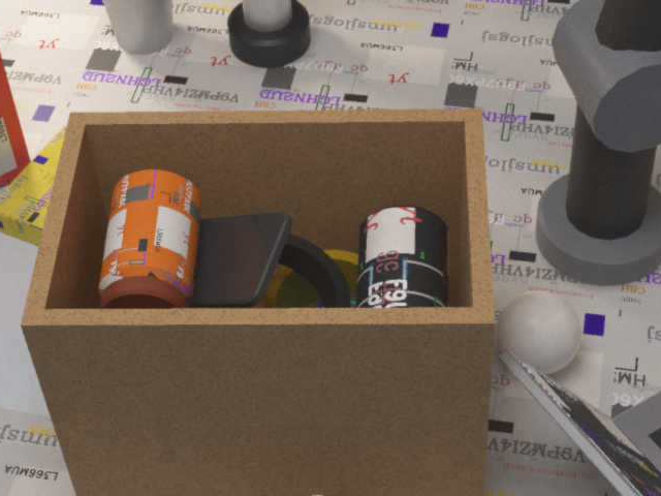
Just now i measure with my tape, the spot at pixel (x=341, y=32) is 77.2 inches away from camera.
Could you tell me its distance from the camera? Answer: 77.2 inches
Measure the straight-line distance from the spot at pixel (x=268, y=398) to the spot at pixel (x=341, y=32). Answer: Approx. 31.3 inches
